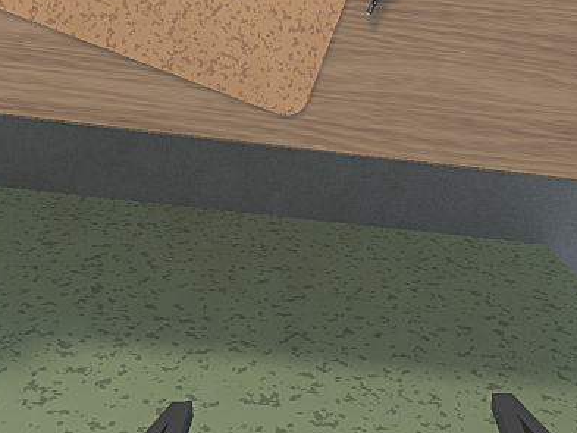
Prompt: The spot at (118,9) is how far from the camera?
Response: The camera is 43 centimetres from the spot at (118,9).

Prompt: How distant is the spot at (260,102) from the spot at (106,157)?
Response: ~73 centimetres

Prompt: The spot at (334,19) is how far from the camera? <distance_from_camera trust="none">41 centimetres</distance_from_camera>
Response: Somewhere near 42 centimetres.

